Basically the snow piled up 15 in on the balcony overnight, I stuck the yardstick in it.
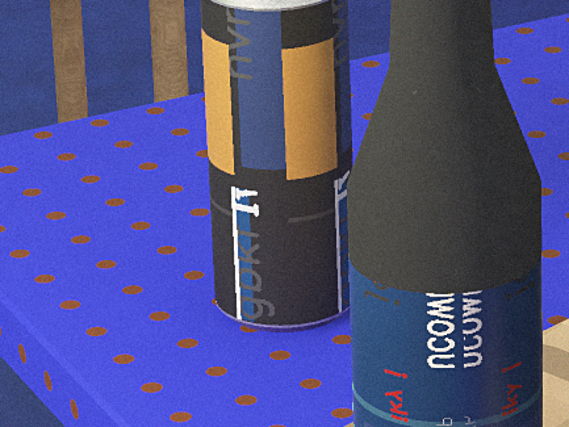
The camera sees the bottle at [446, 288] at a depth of 42 in.
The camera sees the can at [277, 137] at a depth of 49.8 in.
